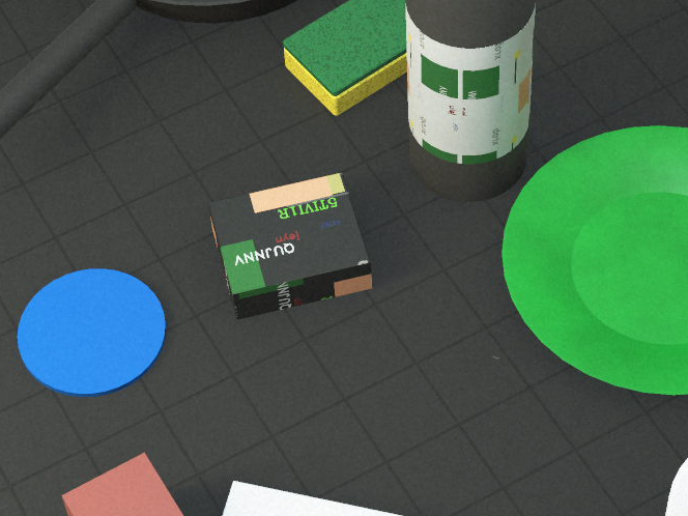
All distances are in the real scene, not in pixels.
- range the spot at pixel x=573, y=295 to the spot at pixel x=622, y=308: 3 centimeters.
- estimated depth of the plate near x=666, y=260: 129.8 centimeters.
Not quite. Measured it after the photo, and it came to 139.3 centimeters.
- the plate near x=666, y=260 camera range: 139.3 centimeters.
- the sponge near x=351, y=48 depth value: 147.6 centimeters.
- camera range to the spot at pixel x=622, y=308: 137.3 centimeters.
